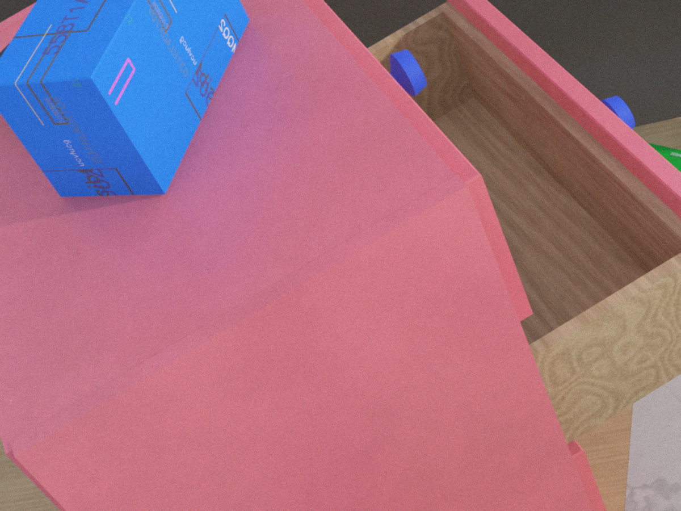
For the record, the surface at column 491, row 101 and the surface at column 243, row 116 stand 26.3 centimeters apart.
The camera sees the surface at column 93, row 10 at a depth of 50.9 centimeters.
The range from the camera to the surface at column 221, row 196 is 50.9 centimeters.
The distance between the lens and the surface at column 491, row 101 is 76.4 centimeters.
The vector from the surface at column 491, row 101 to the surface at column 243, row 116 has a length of 26.3 centimeters.
